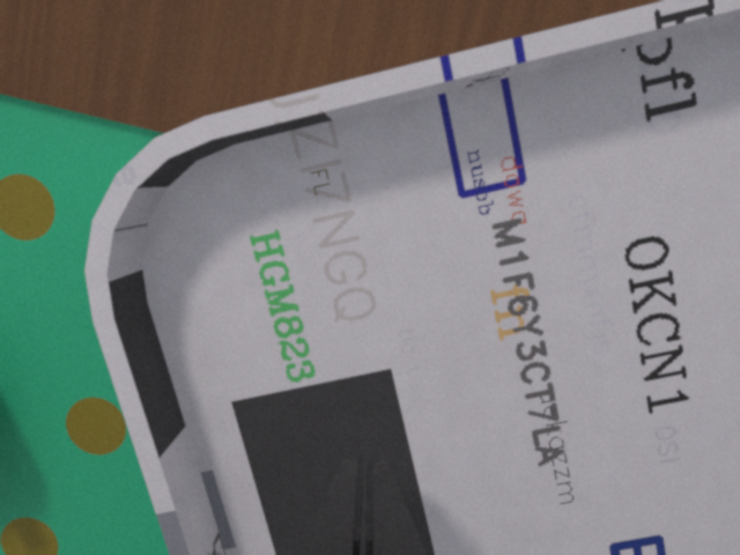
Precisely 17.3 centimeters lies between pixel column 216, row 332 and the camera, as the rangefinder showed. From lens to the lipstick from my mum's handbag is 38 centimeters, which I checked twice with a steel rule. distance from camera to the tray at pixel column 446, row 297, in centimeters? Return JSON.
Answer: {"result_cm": 16.8}
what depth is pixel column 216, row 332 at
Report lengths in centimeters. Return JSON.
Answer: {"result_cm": 17.3}
